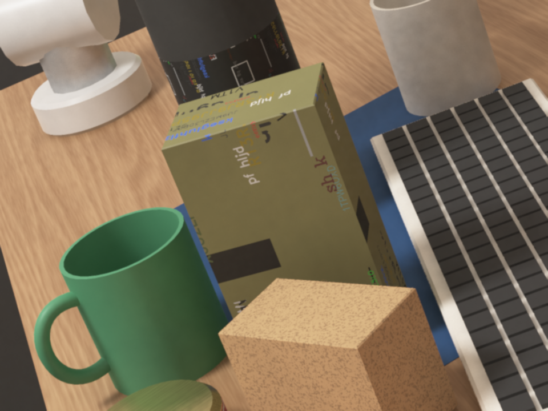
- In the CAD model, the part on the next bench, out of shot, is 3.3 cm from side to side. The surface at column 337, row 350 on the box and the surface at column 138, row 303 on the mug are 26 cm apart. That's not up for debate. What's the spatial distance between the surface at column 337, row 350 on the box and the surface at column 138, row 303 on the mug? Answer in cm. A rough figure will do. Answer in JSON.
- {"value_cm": 26}
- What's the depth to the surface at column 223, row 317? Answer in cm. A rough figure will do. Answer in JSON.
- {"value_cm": 139}
